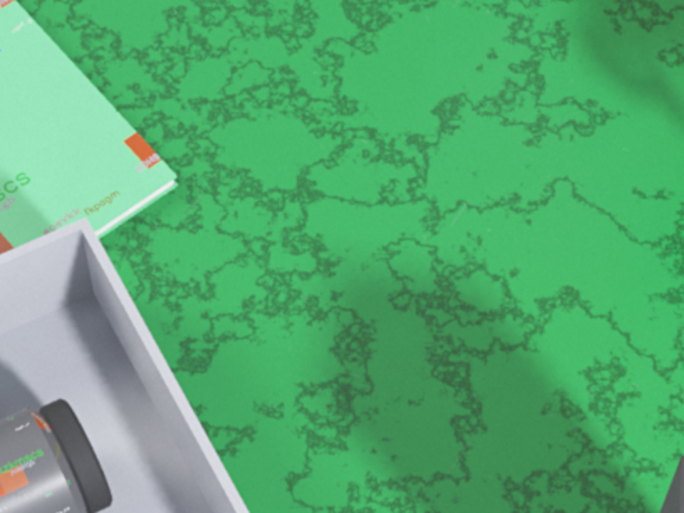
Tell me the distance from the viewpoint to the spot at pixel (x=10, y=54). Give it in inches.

The distance between the lens and the spot at pixel (x=10, y=54) is 49.2 in.

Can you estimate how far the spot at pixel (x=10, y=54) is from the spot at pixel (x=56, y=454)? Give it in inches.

A straight line from the spot at pixel (x=56, y=454) to the spot at pixel (x=10, y=54) would be 11.7 in long.

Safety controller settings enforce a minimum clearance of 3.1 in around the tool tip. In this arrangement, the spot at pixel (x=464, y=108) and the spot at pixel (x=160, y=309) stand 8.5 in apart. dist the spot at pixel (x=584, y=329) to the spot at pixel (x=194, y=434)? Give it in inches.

The segment joining the spot at pixel (x=584, y=329) and the spot at pixel (x=194, y=434) has a length of 9.4 in.

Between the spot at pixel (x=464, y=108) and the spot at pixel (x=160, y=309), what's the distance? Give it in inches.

The segment joining the spot at pixel (x=464, y=108) and the spot at pixel (x=160, y=309) has a length of 8.5 in.

